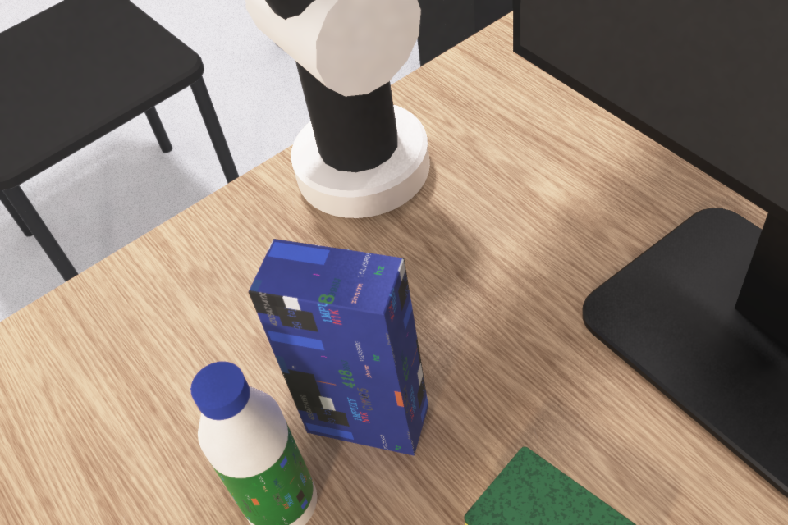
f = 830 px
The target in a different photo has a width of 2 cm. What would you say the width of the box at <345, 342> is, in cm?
Somewhere near 9.1 cm.

